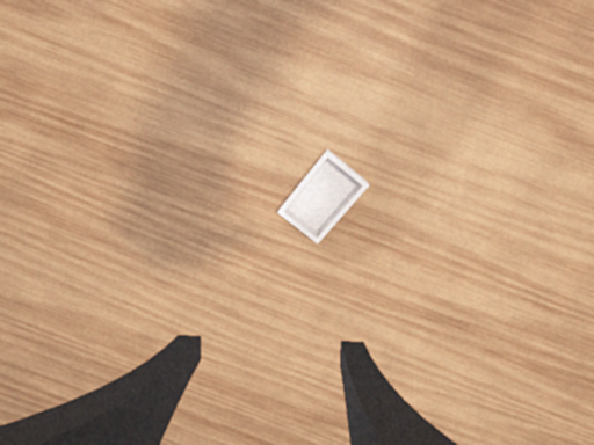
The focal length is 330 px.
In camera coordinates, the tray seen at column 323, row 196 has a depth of 40.6 centimeters.
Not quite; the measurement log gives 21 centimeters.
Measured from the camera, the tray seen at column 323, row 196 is 21 centimeters away.
